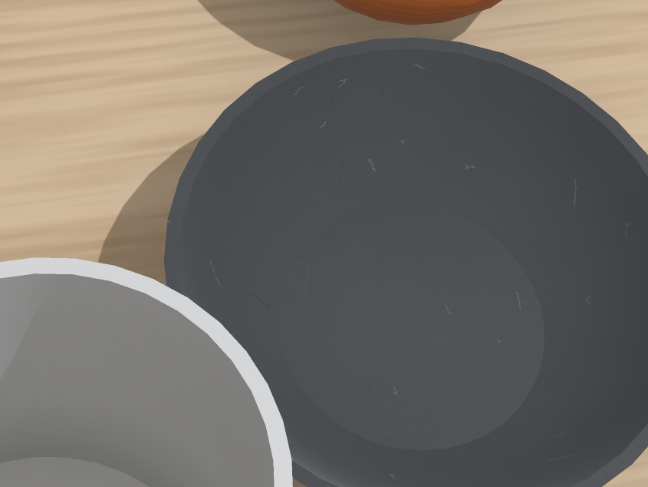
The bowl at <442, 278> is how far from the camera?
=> 41.3 centimeters, roughly.
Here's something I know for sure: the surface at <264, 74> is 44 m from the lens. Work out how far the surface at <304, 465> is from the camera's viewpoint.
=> The camera is 36.3 centimeters from the surface at <304, 465>.
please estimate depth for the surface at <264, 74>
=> 44 m can't be right. It looks like about 43.6 centimeters.
